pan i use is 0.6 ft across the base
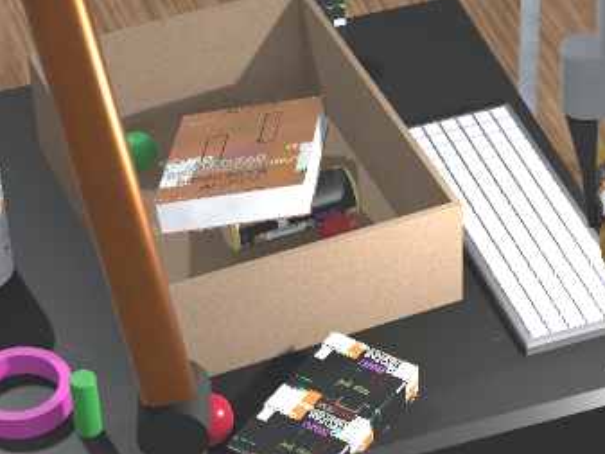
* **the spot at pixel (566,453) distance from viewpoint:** 6.8 ft
